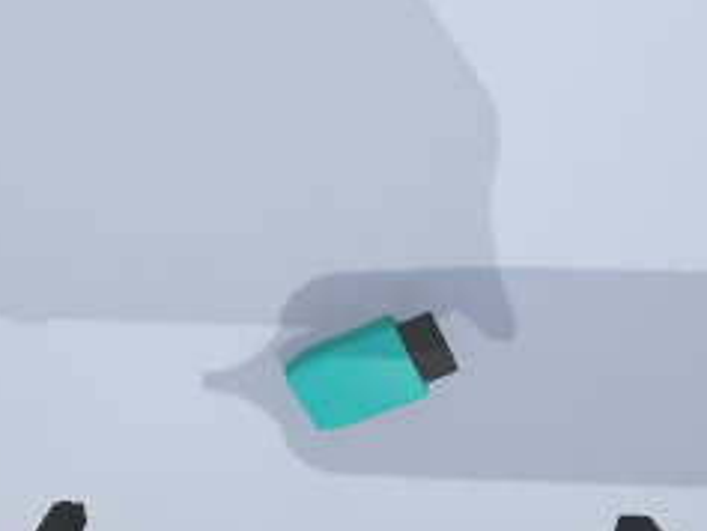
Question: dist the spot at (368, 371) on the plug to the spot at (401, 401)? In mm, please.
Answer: Approx. 12 millimetres.

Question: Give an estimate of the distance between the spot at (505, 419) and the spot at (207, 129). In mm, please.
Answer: Approx. 106 millimetres.

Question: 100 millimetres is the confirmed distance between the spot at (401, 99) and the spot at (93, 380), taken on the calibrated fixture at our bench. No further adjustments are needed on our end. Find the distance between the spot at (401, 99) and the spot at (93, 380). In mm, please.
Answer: 100 millimetres.

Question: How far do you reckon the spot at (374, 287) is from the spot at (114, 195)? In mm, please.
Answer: Approx. 61 millimetres.

